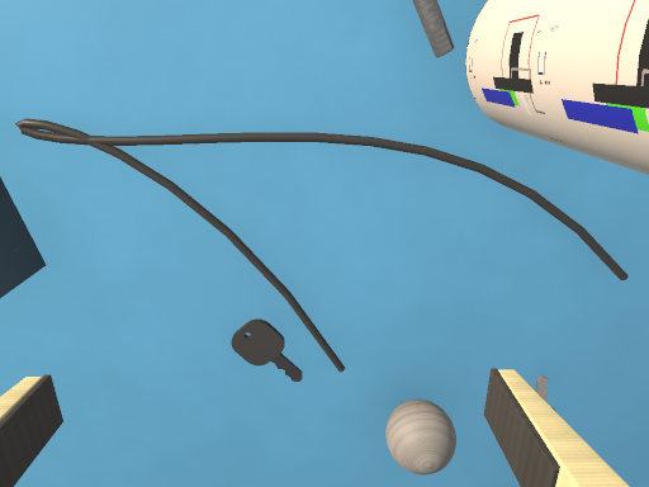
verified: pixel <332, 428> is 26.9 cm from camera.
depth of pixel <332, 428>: 26.9 cm
